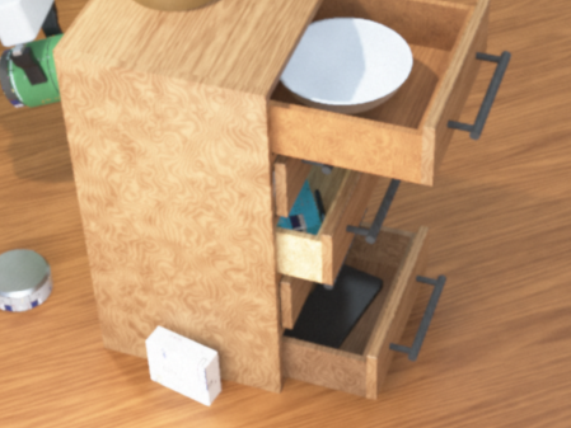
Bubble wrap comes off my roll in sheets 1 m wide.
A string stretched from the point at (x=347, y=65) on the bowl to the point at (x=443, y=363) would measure 0.41 m.
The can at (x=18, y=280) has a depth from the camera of 1.92 m.
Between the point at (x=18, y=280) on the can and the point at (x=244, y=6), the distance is 0.53 m.
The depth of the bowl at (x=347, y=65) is 1.66 m.
